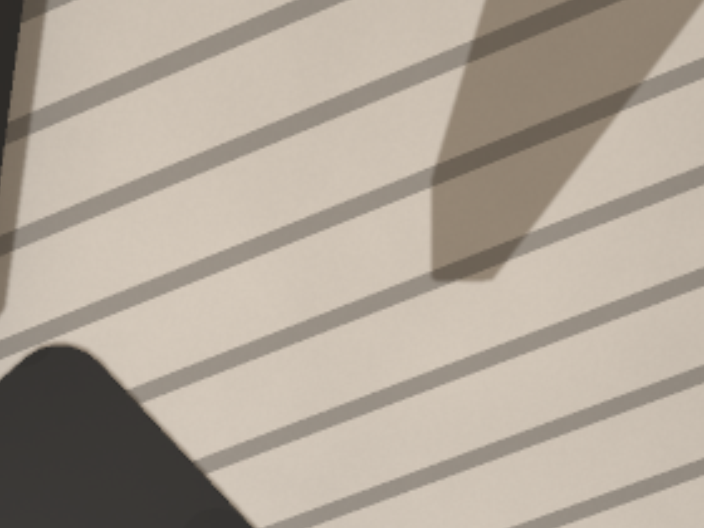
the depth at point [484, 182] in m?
About 0.118 metres
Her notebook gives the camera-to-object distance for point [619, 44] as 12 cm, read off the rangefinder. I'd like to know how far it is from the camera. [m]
0.12 metres
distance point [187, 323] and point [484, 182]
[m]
About 0.053 metres
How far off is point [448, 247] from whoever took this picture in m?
About 0.121 metres
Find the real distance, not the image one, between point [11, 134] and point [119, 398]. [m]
About 0.046 metres
